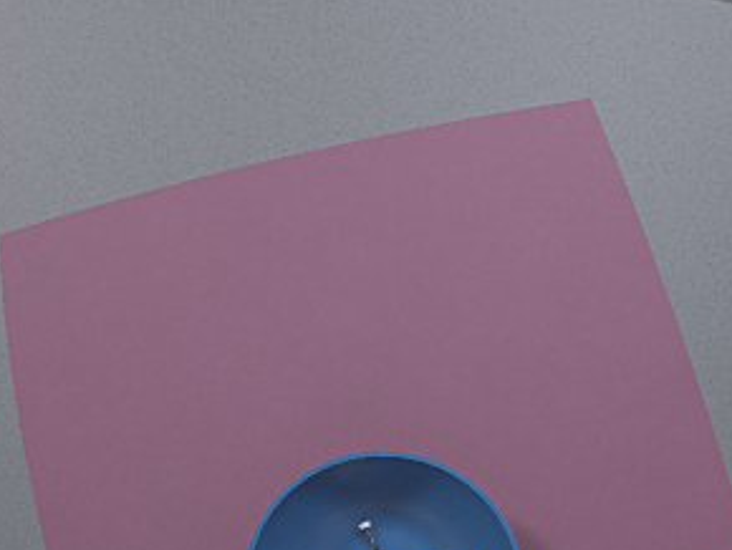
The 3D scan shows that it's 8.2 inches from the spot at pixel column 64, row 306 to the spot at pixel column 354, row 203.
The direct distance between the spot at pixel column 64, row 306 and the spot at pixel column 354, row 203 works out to 8.2 inches.
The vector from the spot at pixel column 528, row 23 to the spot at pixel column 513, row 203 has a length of 6.3 inches.
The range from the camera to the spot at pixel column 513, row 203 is 18.2 inches.
